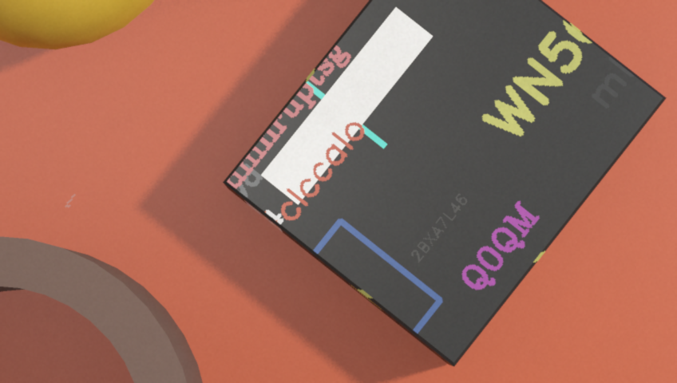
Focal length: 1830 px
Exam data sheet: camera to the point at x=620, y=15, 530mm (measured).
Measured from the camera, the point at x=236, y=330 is 524mm away.
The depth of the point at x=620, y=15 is 530mm.
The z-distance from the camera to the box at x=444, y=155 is 499mm.
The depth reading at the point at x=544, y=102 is 500mm.
